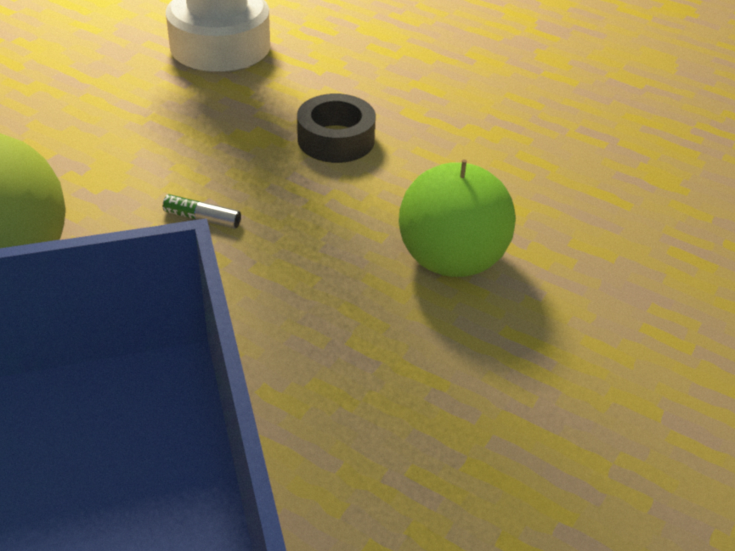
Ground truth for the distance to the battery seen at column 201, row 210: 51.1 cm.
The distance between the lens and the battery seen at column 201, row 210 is 51.1 cm.
